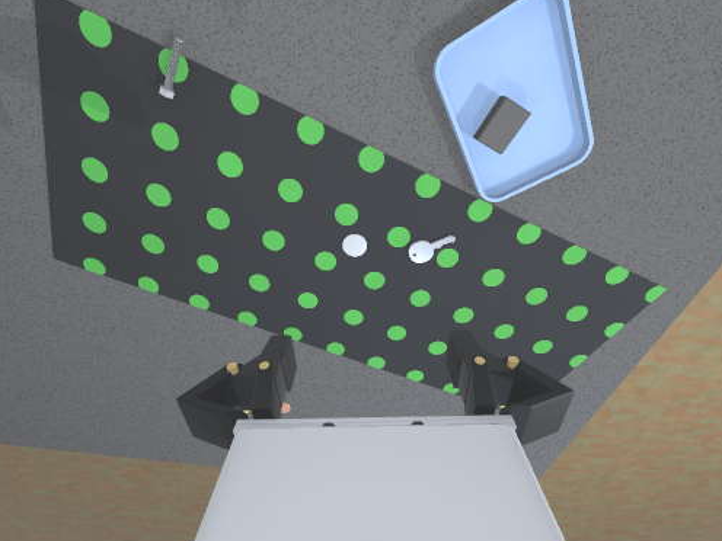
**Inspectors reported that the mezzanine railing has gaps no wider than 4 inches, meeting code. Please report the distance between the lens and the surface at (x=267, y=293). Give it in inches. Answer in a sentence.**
The surface at (x=267, y=293) is at a depth of 13.8 inches.

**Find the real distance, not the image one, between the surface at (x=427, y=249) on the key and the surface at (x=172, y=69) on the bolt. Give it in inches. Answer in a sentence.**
A straight line from the surface at (x=427, y=249) on the key to the surface at (x=172, y=69) on the bolt would be 10.1 inches long.

